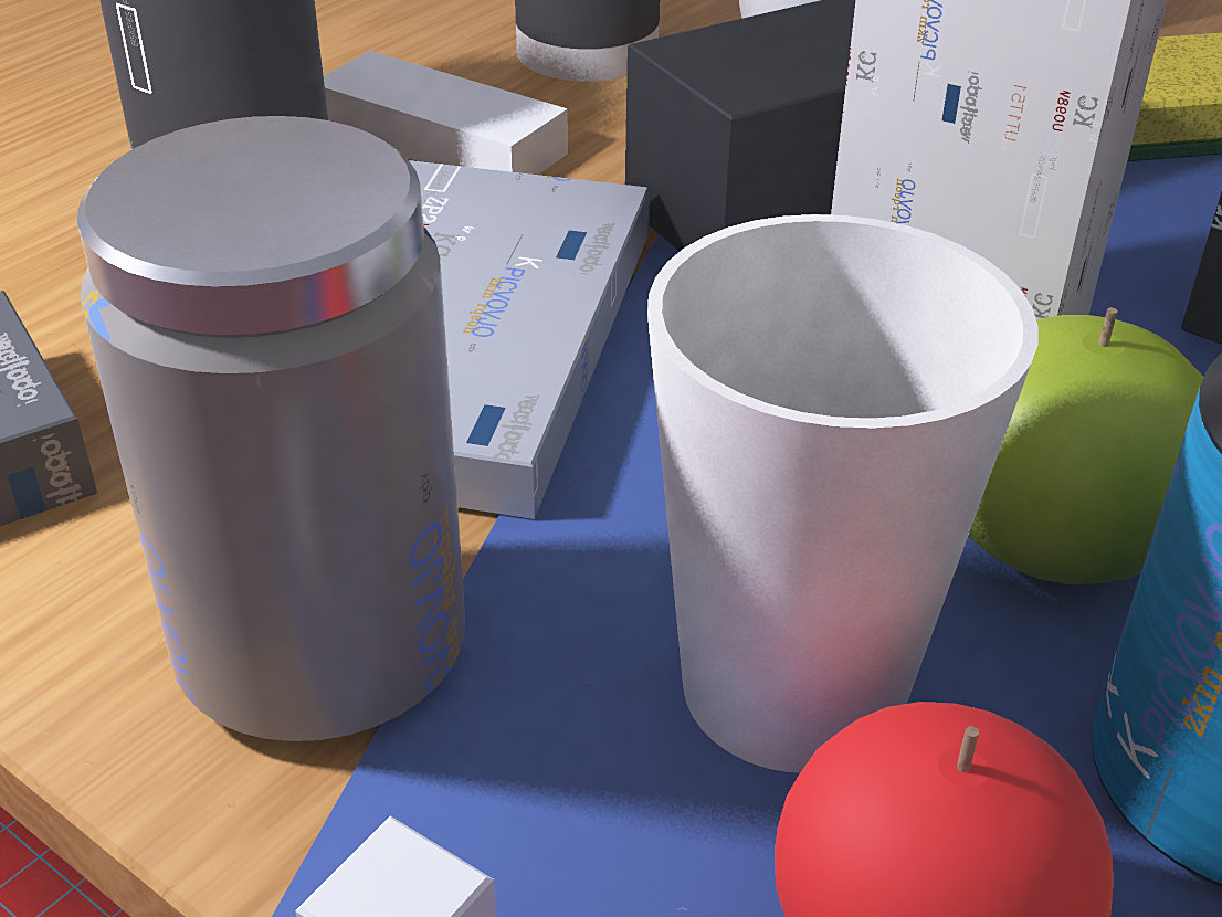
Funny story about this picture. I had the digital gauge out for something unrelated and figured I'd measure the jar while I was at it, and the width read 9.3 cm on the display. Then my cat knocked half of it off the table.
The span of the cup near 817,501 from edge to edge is 8.9 cm.
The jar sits 38.9 cm from the camera.
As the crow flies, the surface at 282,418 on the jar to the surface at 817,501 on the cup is 13.8 cm.
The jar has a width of 9.3 cm.
